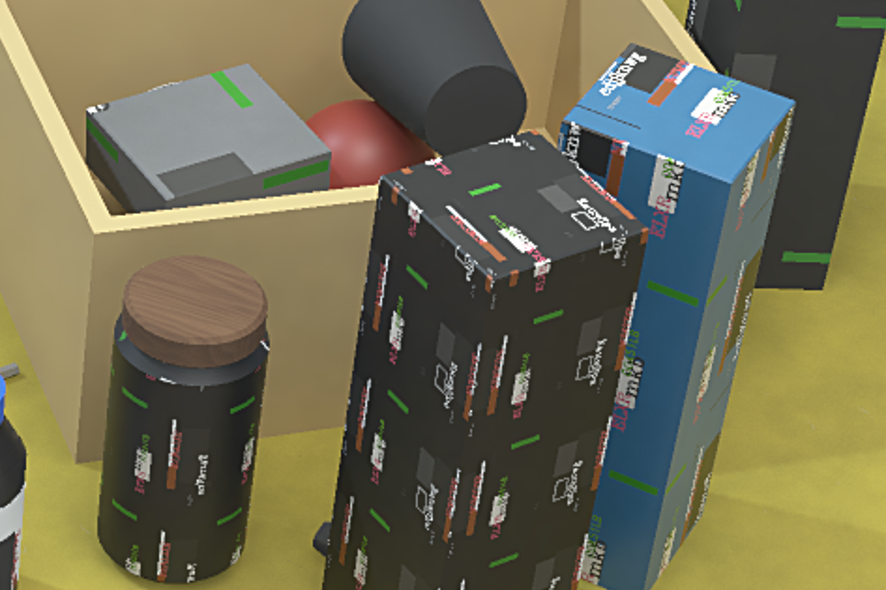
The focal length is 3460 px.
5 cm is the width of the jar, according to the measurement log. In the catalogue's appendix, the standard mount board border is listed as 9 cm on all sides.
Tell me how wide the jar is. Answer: 5 cm.
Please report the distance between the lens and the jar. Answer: 114 cm.
